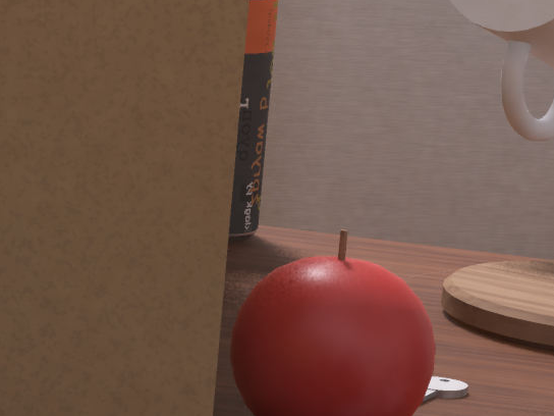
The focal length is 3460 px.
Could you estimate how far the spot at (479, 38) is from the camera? about 480 cm
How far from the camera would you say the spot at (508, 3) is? about 148.9 cm
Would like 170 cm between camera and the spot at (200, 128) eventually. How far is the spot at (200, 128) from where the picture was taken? about 111.8 cm
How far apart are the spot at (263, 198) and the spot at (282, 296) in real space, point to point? about 357.5 cm
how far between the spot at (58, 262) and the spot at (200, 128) about 6.3 cm
